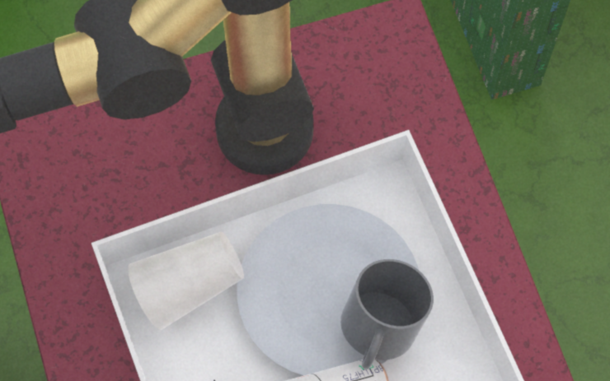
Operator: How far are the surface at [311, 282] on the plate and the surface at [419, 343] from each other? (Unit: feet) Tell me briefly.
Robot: About 0.5 feet.
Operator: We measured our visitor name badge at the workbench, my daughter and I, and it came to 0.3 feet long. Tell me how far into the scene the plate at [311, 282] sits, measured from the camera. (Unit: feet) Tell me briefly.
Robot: About 5.5 feet from the camera.
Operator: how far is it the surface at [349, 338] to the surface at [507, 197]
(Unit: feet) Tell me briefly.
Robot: ~3.4 feet
